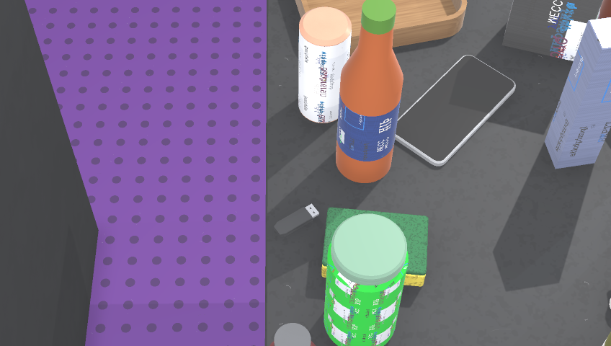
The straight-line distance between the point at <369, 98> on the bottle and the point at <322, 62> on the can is 4 in.
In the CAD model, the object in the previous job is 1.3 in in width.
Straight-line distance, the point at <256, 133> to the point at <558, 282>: 46 in.
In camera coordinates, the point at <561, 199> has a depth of 40 in.
